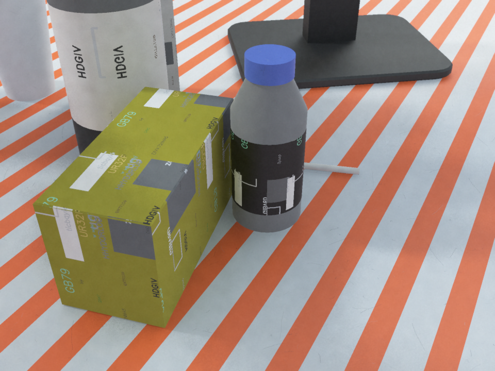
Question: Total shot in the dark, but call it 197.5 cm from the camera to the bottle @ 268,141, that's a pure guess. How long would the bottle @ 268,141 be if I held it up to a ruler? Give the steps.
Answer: Distance ≈ 35.2 cm
Endpoints: (268, 44), (268, 232)
Span in the image = 232 − 44 = 188 px
Focal length ≈ 560 px
Physical span = distance × span in the image / focal length = 35.2 × 188 / 560 = 11.8 cm
